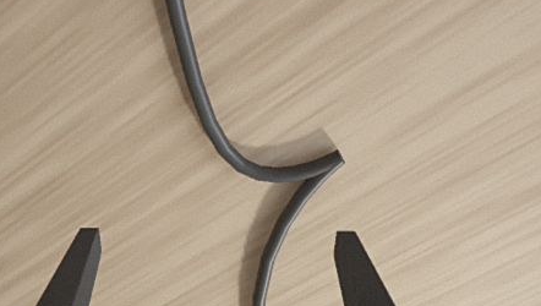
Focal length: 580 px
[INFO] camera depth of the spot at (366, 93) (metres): 0.222
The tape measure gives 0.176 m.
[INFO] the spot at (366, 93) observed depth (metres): 0.176
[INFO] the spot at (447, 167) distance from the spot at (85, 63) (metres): 0.117
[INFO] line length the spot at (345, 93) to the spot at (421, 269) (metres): 0.076
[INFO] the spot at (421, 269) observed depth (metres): 0.214
